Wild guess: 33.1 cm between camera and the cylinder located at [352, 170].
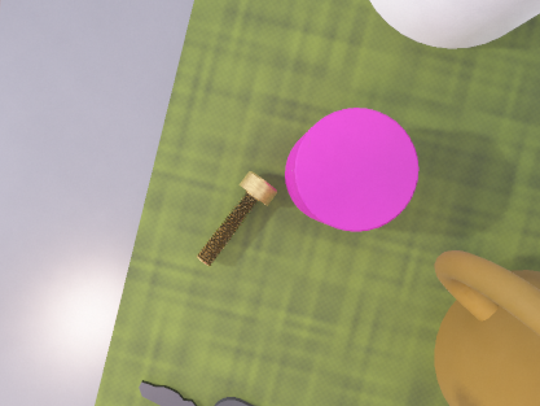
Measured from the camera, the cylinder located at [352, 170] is 18.1 cm away.
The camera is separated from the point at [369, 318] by 22.8 cm.
